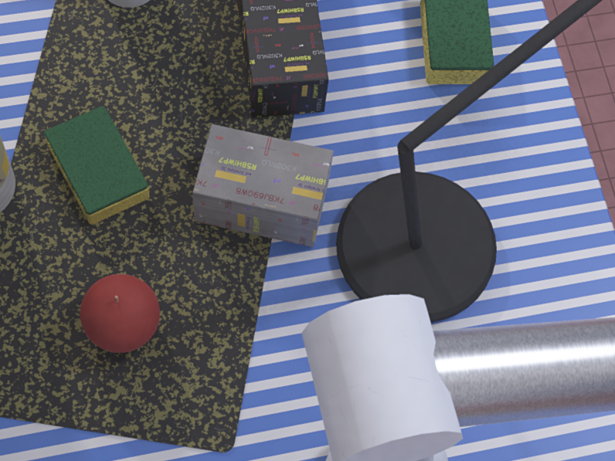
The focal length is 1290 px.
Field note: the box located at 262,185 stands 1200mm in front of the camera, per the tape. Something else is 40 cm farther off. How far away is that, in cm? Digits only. 160
